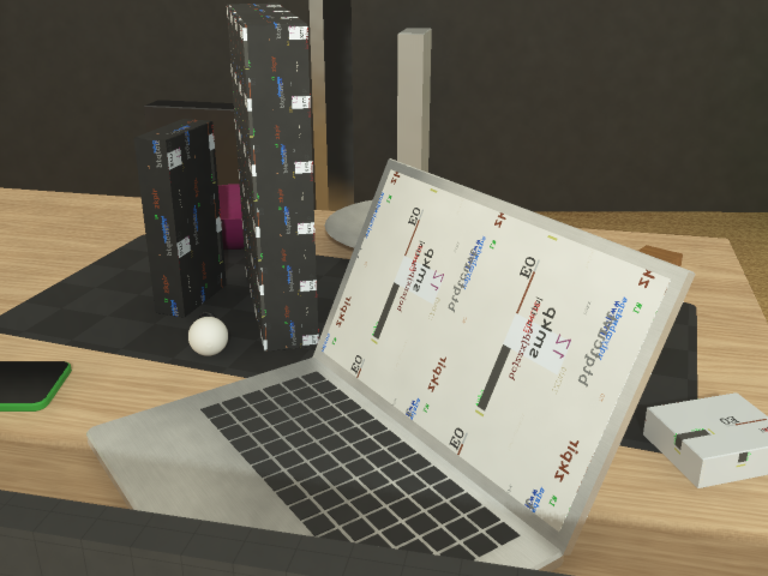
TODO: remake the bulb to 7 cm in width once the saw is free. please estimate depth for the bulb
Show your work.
Physical size ≈ 3.7 cm
Edge pixels: (193, 349), (221, 321)
Apparent size = sqrt((221 - 193)^2 + (349 - 321)^2) = 40 px
Focal length ≈ 830 px
Depth = focal length * physical size / apparent size = 830 * 3.7 / 40 = 76.8 cm
